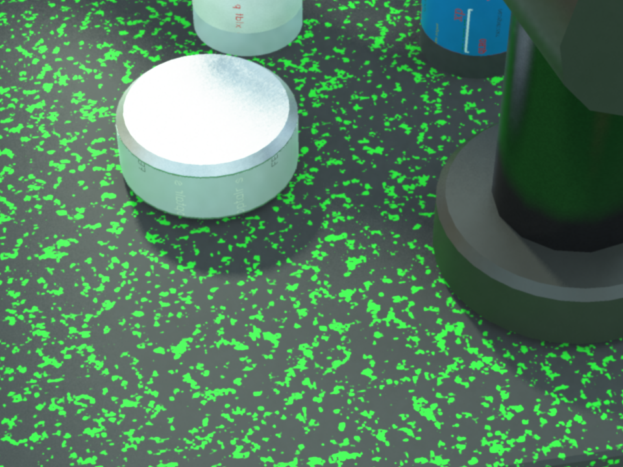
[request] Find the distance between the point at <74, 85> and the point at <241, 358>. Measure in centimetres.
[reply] 19.9
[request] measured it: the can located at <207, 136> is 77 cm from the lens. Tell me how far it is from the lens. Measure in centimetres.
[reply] 77
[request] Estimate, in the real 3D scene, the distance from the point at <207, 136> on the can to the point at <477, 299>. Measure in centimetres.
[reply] 14.6
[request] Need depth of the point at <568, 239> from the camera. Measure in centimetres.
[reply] 71.4
